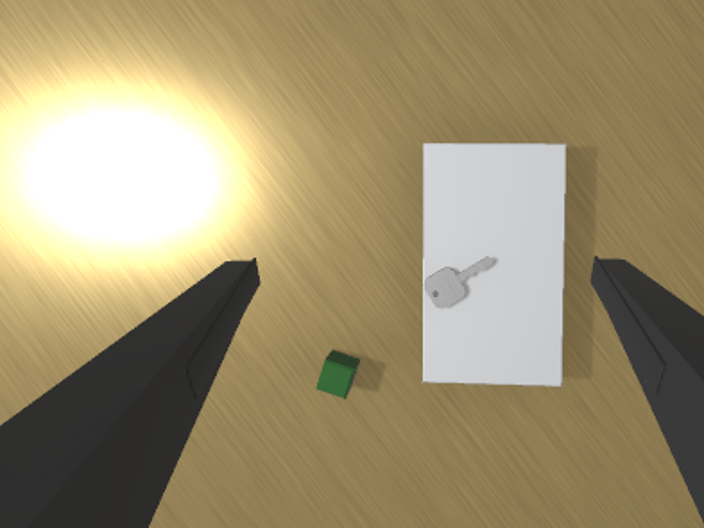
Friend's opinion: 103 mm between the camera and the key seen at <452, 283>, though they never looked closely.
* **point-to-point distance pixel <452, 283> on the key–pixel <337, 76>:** 169 mm.
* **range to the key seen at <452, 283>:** 304 mm.
